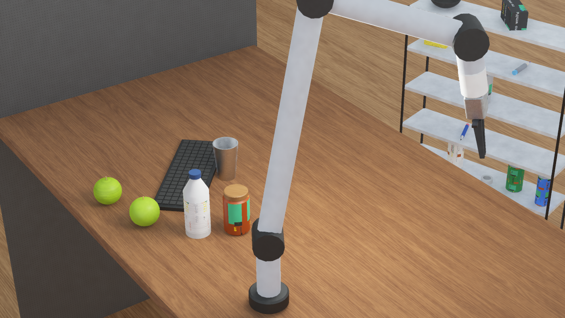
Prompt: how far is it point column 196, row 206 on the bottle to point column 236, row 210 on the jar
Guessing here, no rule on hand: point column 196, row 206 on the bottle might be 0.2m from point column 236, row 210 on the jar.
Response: 0.1m

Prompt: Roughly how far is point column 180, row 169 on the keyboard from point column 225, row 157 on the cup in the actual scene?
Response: 0.15m

